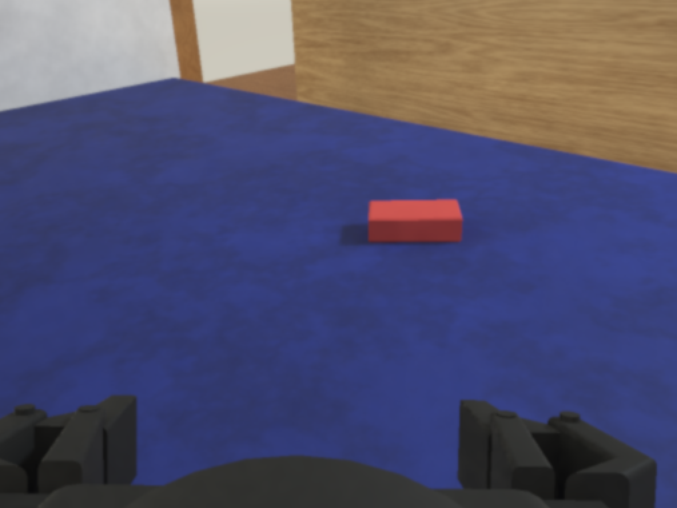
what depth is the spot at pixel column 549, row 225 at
0.439 metres

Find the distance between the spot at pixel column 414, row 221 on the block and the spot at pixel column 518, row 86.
0.576 metres

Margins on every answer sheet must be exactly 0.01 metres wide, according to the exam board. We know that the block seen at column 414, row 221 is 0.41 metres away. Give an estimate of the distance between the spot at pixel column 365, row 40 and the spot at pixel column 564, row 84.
0.364 metres

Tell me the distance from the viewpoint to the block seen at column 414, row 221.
0.41 metres

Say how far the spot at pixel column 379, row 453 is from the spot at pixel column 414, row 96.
0.864 metres

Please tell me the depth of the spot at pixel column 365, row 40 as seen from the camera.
1.07 metres

